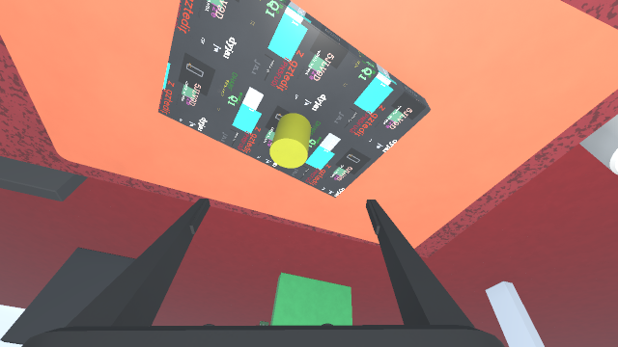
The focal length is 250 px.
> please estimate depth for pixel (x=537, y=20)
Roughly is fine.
roughly 0.21 m
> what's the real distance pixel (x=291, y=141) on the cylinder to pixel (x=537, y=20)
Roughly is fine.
roughly 0.23 m
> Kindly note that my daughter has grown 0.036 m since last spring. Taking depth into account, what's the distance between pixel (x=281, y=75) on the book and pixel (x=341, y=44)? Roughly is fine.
roughly 0.06 m
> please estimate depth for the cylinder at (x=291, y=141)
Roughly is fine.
roughly 0.23 m
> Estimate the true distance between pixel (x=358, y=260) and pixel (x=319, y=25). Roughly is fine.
roughly 1.79 m
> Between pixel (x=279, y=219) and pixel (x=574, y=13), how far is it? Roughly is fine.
roughly 0.41 m
